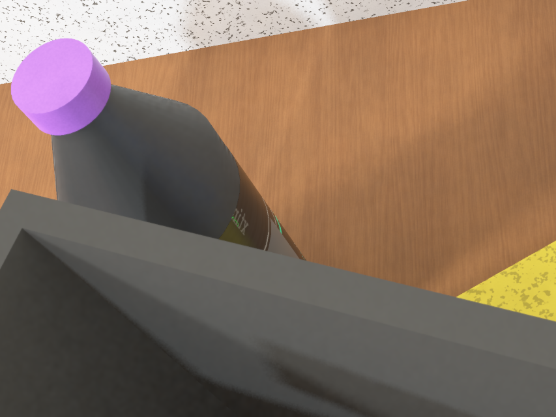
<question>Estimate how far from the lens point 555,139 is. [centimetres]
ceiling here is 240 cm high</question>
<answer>50.9 cm</answer>
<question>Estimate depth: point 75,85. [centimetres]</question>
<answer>33.5 cm</answer>
